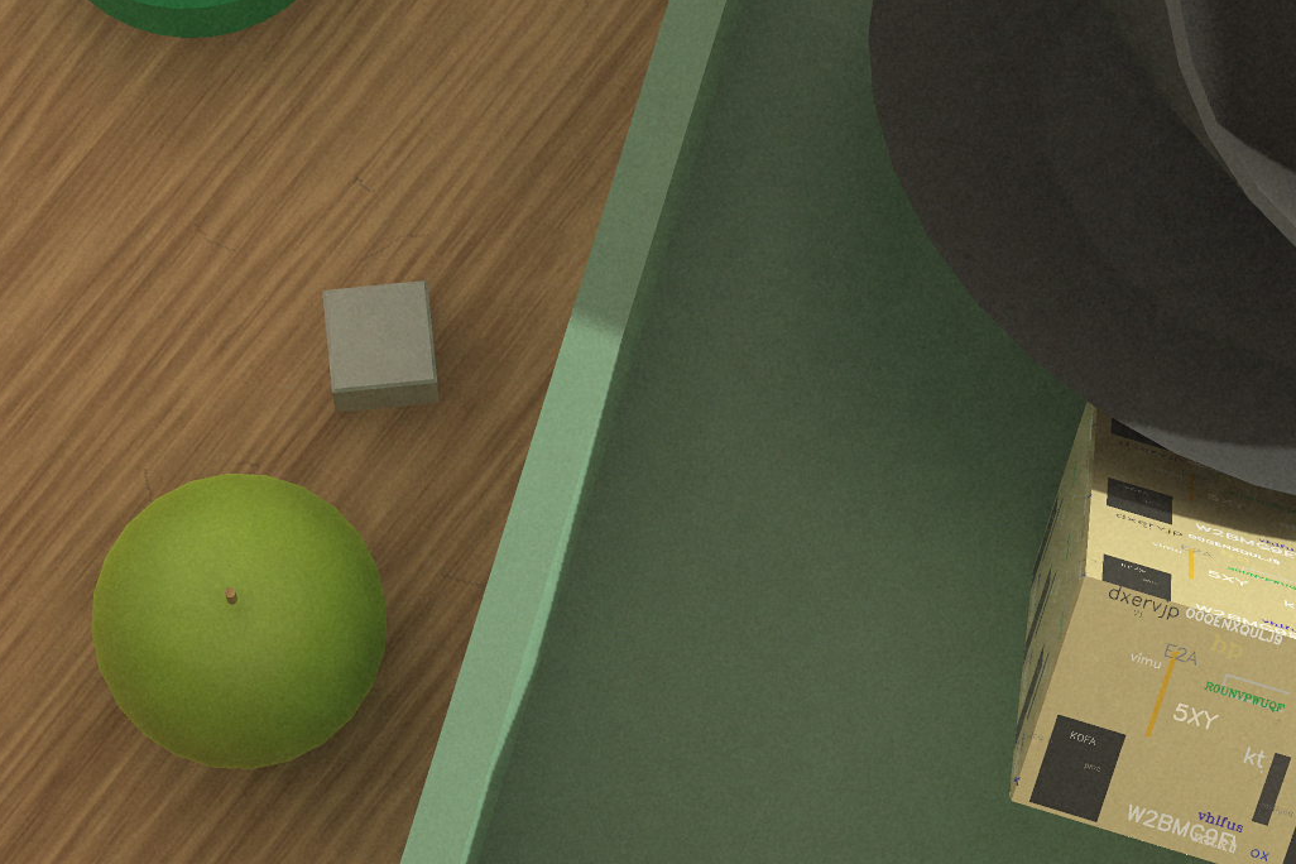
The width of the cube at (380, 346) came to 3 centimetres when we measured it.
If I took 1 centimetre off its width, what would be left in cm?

2

